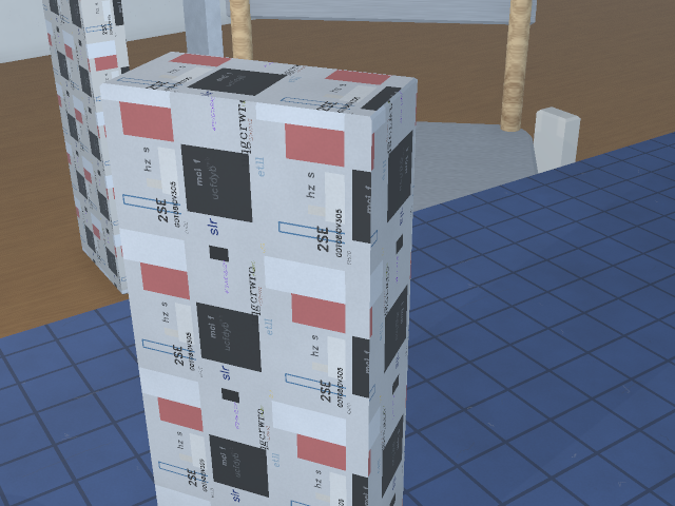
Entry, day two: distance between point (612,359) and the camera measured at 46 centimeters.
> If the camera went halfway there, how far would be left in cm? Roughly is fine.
23
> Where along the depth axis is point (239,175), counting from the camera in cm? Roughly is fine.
26
